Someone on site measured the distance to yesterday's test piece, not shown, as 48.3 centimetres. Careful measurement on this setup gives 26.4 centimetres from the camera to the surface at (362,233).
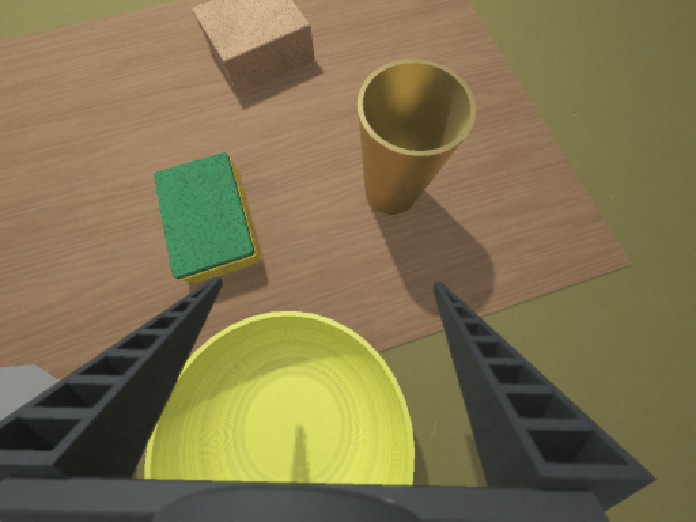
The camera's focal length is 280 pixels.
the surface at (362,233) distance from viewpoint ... 26.4 centimetres
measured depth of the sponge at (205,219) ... 23.6 centimetres
